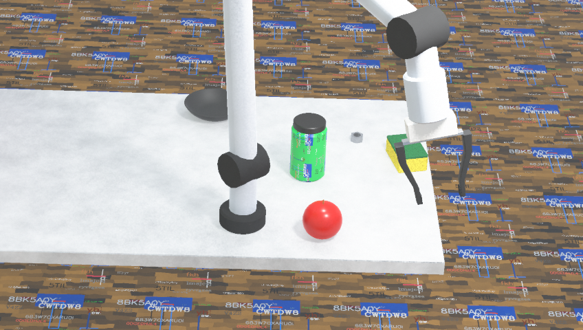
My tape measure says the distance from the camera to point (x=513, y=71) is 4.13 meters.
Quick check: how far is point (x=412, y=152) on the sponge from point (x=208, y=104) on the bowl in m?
about 0.38 meters
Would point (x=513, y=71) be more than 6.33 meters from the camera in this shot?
no
